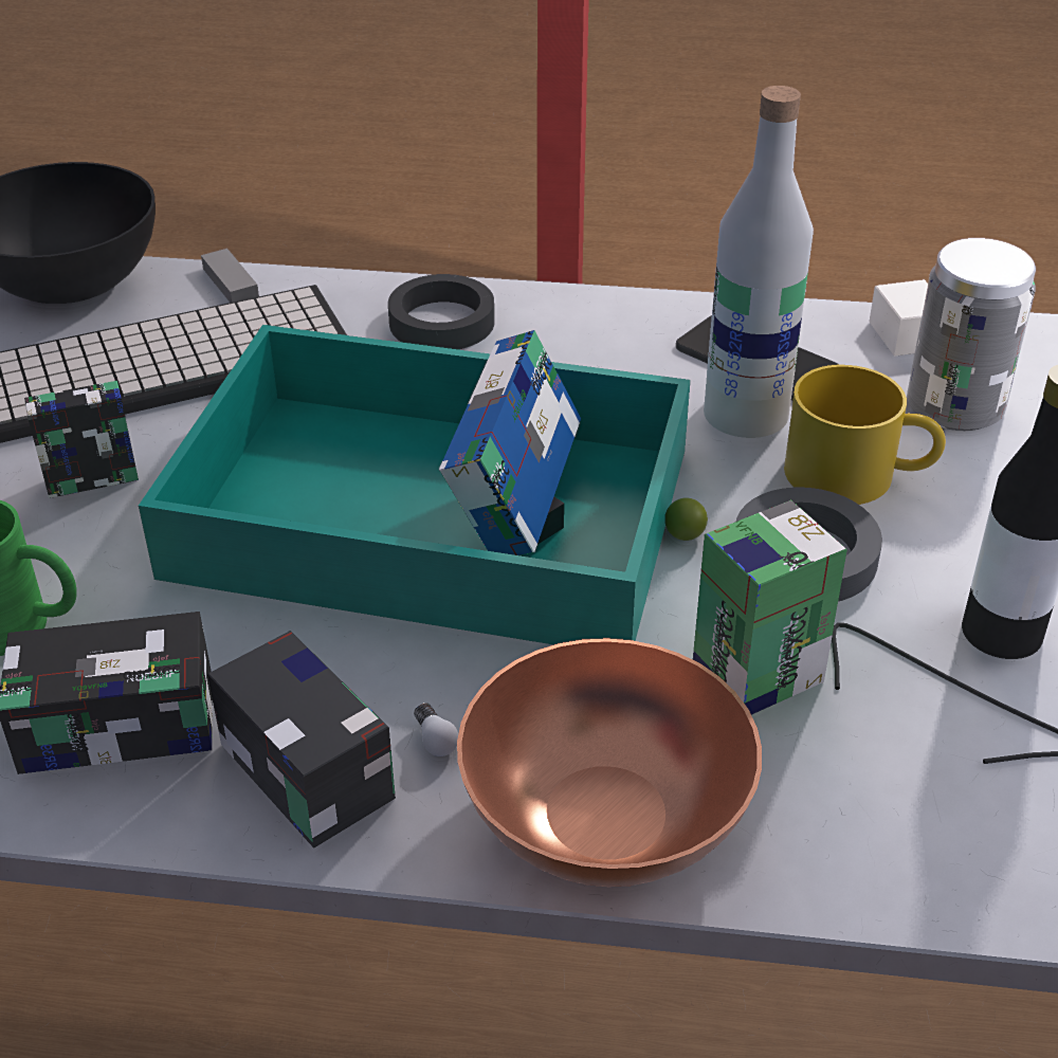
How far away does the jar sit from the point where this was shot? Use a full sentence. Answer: The camera is separated from the jar by 49.9 in.
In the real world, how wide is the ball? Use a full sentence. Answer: The ball has a width of 1.3 in.
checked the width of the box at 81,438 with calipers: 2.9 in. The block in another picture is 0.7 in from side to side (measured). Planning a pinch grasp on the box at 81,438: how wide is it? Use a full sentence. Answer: Width-wise, the box at 81,438 comes in at 2.9 in.
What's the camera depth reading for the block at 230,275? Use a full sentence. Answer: The depth of the block at 230,275 is 59.5 in.
